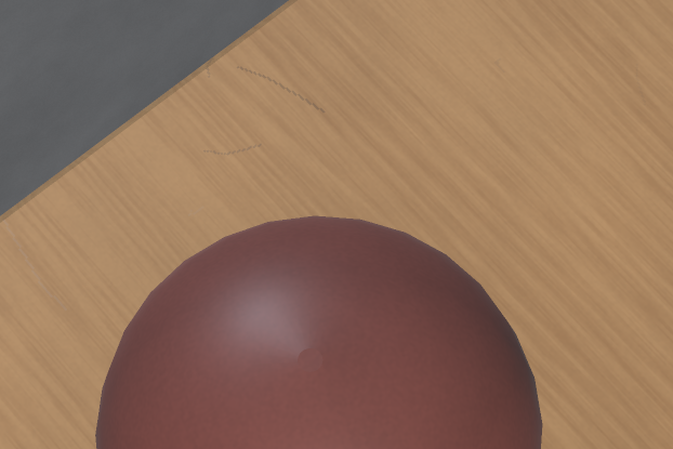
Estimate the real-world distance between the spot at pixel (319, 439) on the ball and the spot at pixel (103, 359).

Roughly 84 mm

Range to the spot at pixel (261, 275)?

Roughly 328 mm

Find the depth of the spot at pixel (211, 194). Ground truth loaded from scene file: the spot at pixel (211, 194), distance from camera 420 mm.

420 mm

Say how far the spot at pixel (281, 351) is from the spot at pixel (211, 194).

Roughly 91 mm

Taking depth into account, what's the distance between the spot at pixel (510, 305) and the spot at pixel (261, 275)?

Roughly 79 mm

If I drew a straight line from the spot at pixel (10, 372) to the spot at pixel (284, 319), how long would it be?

Roughly 88 mm

